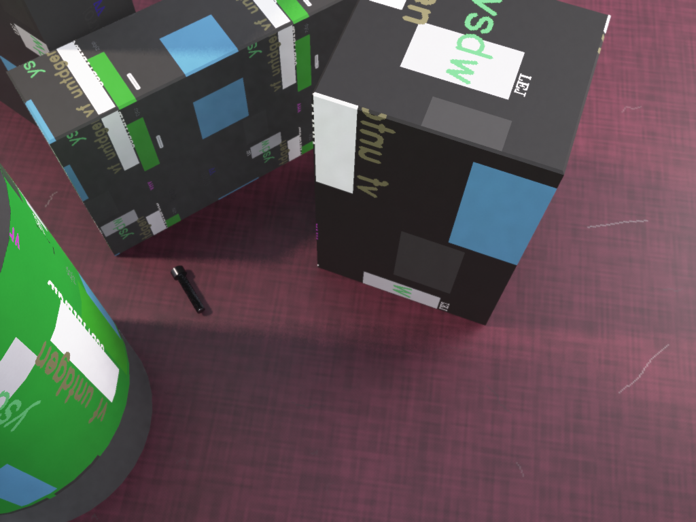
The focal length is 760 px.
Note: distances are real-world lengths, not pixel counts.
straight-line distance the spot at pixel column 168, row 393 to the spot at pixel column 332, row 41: 160 millimetres
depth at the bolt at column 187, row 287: 332 millimetres
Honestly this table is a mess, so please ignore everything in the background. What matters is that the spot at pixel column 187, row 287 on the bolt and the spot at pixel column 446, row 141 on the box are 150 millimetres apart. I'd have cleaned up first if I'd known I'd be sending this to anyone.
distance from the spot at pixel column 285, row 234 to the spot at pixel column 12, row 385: 171 millimetres
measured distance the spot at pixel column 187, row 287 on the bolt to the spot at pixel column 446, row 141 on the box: 150 millimetres
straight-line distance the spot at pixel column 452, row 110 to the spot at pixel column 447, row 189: 29 millimetres
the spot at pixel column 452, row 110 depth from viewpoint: 224 millimetres
